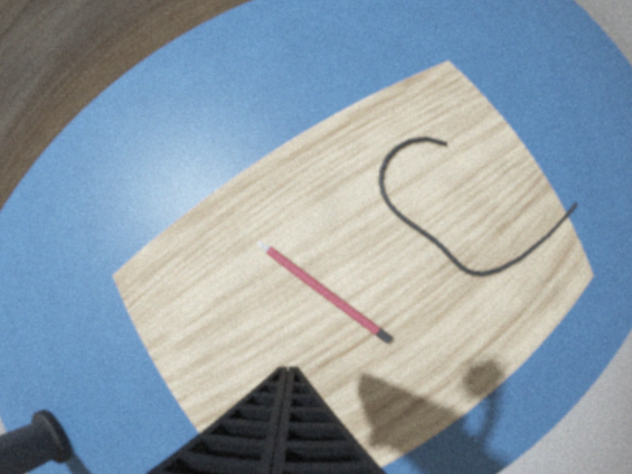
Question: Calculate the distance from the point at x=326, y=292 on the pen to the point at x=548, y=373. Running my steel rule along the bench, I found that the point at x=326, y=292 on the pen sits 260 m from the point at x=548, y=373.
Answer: About 265 mm, going by the photo. Is 260 m a typo?

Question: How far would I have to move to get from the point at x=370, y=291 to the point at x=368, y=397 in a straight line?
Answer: 93 mm

